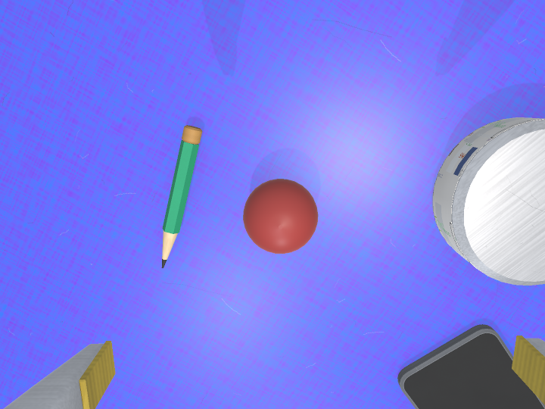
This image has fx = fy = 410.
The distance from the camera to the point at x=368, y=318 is 25.1 cm.
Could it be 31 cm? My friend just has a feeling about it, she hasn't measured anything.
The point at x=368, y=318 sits 25.1 cm from the camera.
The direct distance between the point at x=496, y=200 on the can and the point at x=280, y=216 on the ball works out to 10.5 cm.
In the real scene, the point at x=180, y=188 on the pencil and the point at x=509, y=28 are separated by 19.3 cm, point to point.
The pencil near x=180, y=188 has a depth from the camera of 22.4 cm.
